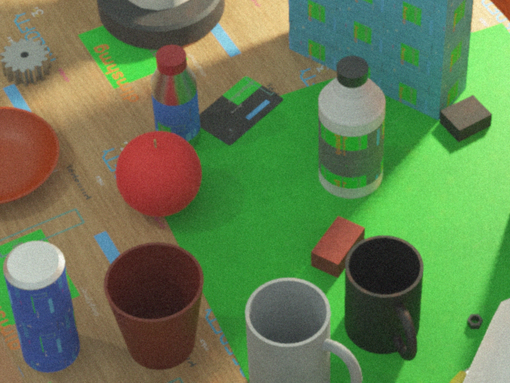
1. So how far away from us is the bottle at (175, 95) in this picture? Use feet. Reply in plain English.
The depth of the bottle at (175, 95) is 5.4 ft.
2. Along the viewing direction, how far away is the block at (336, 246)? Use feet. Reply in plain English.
The distance from the camera to the block at (336, 246) is 5.3 ft.
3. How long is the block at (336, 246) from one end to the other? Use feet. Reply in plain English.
The true length of the block at (336, 246), not its pixel size, is 0.2 ft.
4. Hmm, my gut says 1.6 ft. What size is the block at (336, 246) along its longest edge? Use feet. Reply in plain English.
The longest visible dimension of the block at (336, 246) is 0.2 ft.
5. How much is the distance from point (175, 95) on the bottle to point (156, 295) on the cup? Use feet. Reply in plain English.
The distance from point (175, 95) on the bottle to point (156, 295) on the cup is 0.7 ft.
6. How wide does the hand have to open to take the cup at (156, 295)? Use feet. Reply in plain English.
The physical width of the cup at (156, 295) comes out to 0.3 ft.
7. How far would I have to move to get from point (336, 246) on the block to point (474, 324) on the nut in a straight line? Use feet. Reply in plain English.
From point (336, 246) on the block to point (474, 324) on the nut it is 0.5 ft.
